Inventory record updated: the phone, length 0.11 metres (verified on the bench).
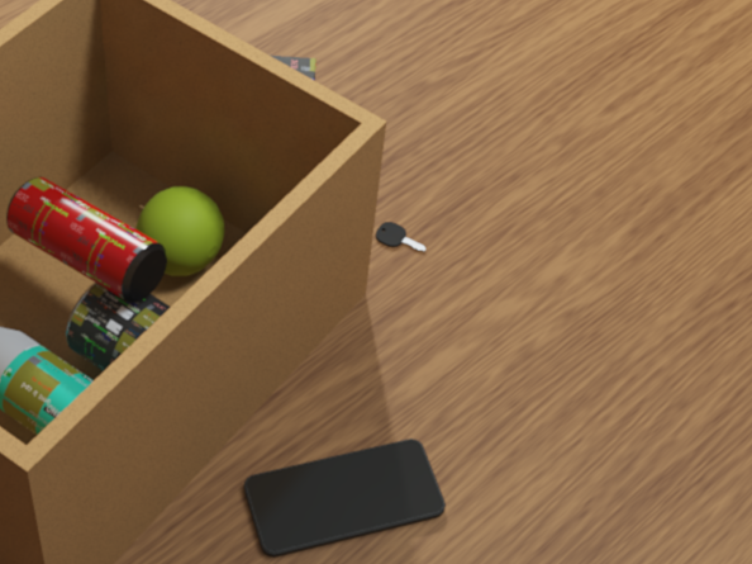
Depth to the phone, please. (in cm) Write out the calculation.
Actual span ≈ 11.0 cm, as given
Edge pixels: (252, 519), (433, 474)
Span in pixels = √((433 - 252)² + (519 - 474)²) = 187 px
Focal length ≈ 1510 px
Depth = focal length · actual span / span in pixels = 1510 · 11.0 / 187 = 88.8 cm
